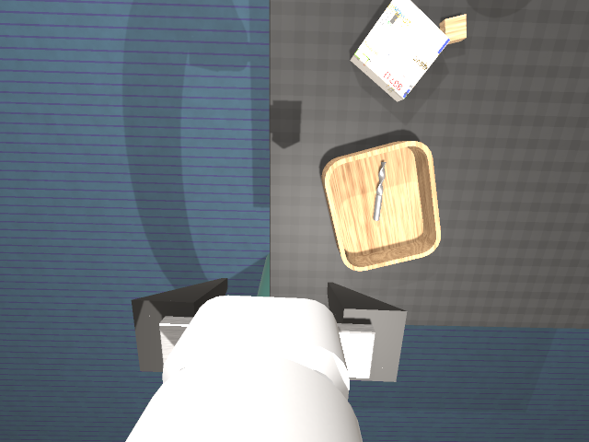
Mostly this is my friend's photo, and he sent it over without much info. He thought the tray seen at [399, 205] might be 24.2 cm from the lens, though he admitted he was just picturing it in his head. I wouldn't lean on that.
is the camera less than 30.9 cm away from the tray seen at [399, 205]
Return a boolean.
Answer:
False
